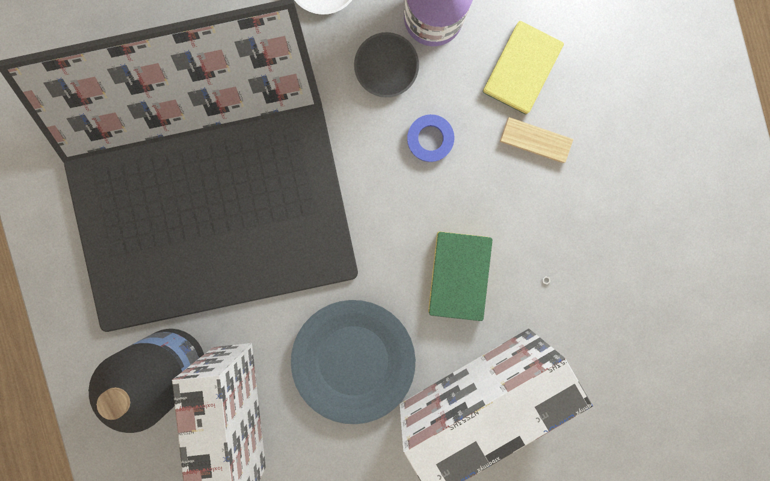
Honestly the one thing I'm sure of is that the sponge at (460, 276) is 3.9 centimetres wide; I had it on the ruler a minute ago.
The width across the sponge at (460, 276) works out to 3.9 centimetres.
